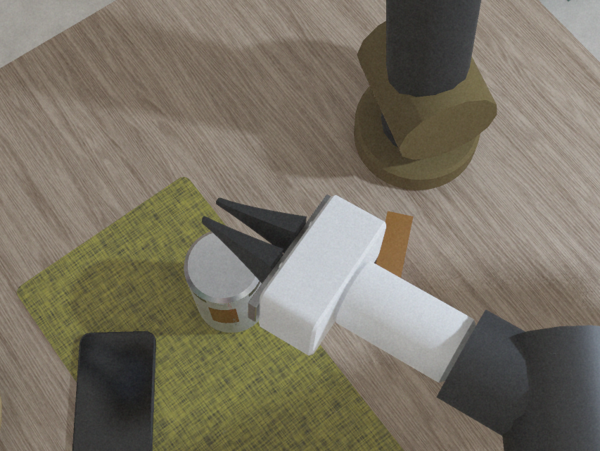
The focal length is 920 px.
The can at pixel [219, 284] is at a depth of 33.6 in.
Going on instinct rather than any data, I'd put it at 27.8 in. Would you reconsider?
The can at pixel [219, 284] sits 33.6 in from the camera.
